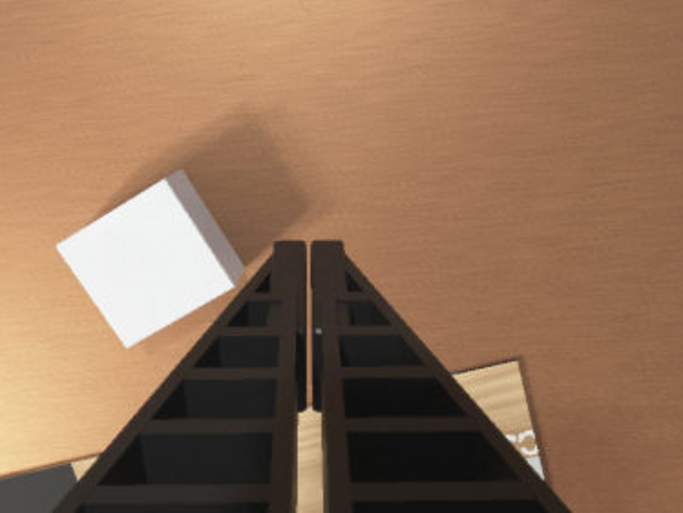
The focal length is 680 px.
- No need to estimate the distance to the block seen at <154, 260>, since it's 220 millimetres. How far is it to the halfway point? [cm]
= 11
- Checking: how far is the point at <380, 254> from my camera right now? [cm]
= 24.2
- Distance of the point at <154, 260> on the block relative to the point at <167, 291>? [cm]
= 1.1
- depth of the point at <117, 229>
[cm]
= 21.7
